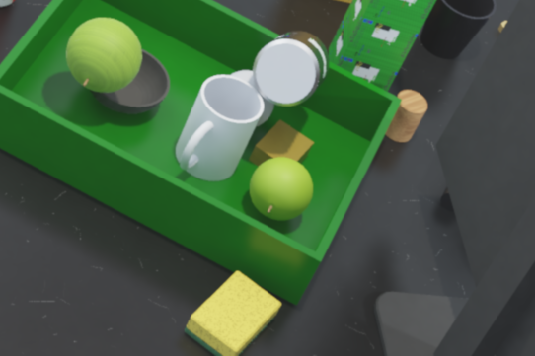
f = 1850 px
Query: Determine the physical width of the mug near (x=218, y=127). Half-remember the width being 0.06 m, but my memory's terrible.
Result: I'd say 0.07 m.
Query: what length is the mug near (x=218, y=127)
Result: Estimated 0.12 m.
